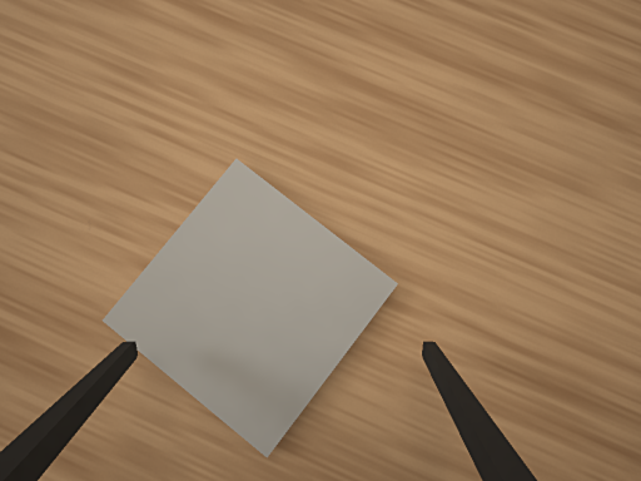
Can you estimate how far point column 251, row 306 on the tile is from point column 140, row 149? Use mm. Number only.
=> 76
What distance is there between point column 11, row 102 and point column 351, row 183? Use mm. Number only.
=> 139
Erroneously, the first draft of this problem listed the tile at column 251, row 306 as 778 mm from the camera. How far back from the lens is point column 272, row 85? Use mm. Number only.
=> 129
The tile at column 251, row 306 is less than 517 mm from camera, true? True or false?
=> True
